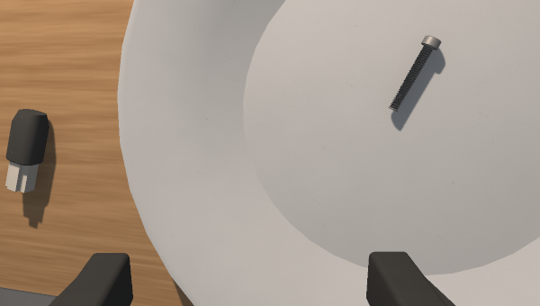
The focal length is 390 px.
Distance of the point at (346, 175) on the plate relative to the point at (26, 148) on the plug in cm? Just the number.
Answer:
15
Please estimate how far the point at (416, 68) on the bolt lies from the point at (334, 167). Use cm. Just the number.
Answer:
5
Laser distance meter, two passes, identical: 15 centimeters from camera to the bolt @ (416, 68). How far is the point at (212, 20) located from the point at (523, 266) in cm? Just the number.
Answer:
15
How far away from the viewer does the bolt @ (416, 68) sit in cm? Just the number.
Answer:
15
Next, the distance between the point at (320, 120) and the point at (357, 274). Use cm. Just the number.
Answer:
7
